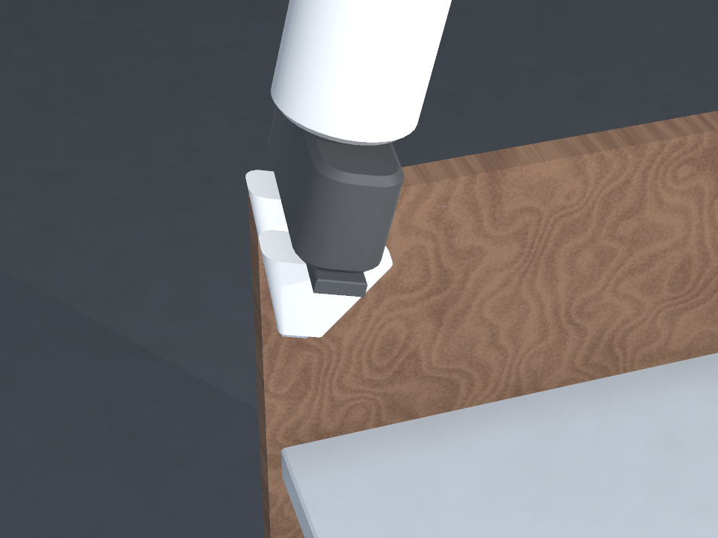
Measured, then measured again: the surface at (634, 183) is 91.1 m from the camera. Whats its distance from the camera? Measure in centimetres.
Roughly 91.1 cm. The 91.1 m figure must have the wrong number or unit.

